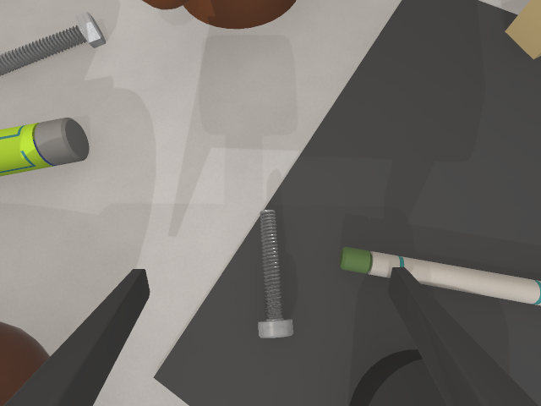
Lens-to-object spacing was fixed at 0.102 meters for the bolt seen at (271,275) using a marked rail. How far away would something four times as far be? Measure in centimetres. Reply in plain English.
It works out to 40.8cm.
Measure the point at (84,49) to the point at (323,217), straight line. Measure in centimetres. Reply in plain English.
14.1cm
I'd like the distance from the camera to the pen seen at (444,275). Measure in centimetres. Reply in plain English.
It's 10.1cm away.
